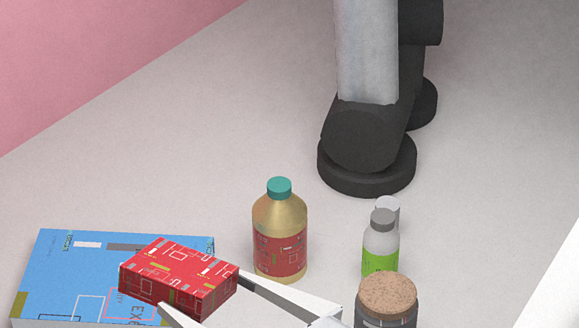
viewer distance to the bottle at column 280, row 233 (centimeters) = 133
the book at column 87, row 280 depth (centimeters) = 135
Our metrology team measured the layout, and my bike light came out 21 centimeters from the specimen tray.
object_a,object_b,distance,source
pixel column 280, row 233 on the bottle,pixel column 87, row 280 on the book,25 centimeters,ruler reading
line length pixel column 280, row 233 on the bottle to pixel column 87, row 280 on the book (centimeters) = 25
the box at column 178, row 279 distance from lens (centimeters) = 99
